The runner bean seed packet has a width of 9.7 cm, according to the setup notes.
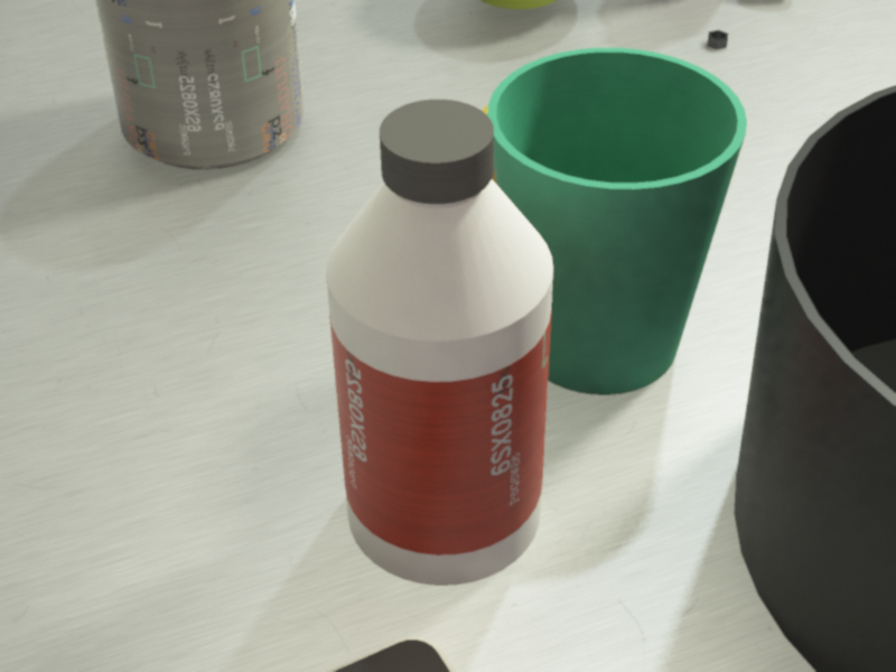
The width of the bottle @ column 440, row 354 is 6.2 cm.
